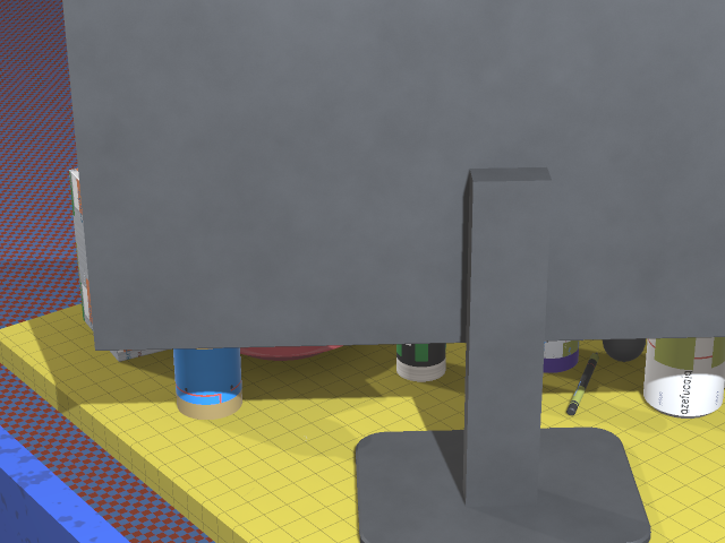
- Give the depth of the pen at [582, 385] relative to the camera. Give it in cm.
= 138.3
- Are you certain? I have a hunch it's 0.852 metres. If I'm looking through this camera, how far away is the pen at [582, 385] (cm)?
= 138.3
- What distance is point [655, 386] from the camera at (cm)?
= 134.2
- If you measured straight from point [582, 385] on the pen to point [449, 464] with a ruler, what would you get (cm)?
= 18
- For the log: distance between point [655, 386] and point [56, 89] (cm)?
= 378.9
